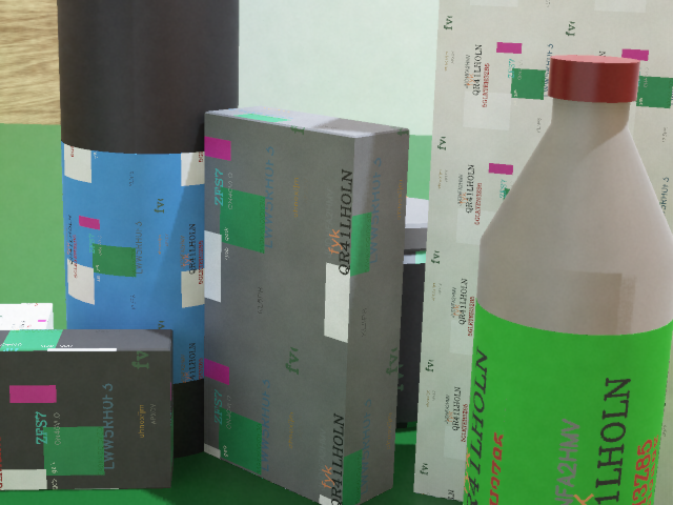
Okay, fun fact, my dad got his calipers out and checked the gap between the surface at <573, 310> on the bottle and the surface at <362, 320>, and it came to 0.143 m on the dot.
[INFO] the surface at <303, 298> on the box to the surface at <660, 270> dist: 0.179 m
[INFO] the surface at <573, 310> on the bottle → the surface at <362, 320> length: 0.143 m
